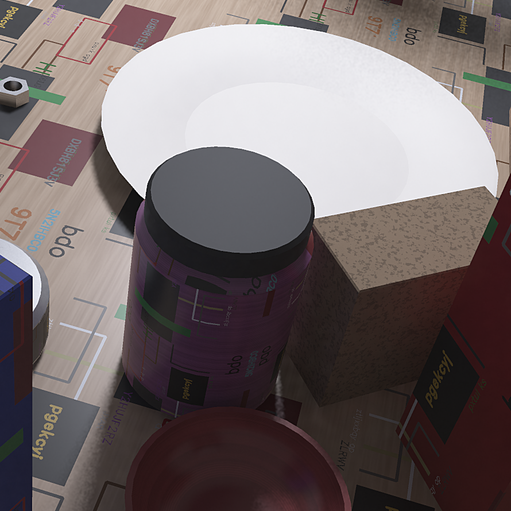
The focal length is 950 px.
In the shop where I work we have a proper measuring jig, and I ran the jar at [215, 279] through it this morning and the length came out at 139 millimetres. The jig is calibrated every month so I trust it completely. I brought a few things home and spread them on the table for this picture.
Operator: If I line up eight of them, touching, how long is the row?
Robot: 1112 millimetres
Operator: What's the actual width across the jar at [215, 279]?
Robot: approx. 88 millimetres
